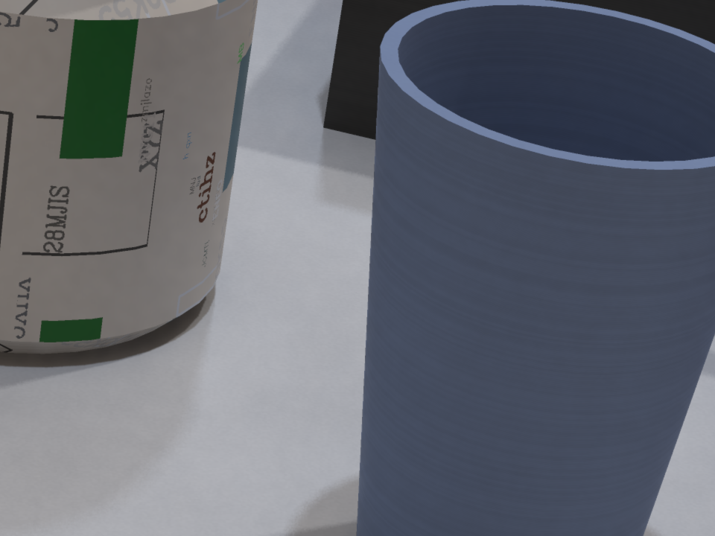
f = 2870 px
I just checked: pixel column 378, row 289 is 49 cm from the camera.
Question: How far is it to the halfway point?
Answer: 24.5 cm

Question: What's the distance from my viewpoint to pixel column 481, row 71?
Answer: Roughly 51.1 cm

